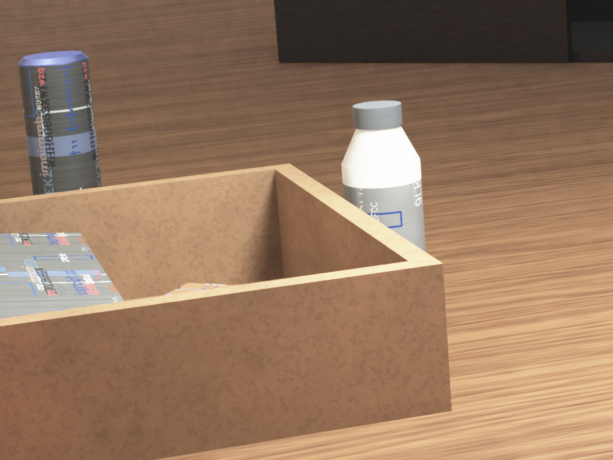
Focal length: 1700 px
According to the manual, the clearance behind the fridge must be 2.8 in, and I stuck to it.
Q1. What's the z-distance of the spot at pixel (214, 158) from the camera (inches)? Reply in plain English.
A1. Its depth is about 61.4 in.

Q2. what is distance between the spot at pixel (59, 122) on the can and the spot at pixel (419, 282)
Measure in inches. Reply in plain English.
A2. 20.8 in or so.

